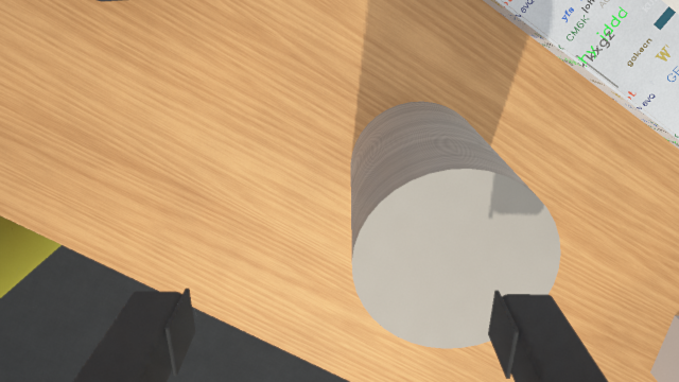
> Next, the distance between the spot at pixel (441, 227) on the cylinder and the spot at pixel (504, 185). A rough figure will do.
~2 centimetres
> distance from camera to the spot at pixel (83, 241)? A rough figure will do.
~24 centimetres
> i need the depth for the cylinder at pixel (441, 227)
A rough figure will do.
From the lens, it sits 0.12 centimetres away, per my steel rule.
0.12 centimetres can't be right. It looks like about 14 centimetres.
